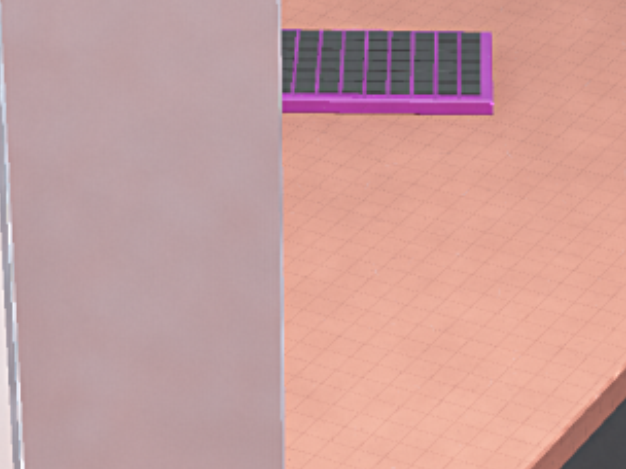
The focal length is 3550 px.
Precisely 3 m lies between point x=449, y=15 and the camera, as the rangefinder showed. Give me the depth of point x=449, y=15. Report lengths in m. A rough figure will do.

3 m

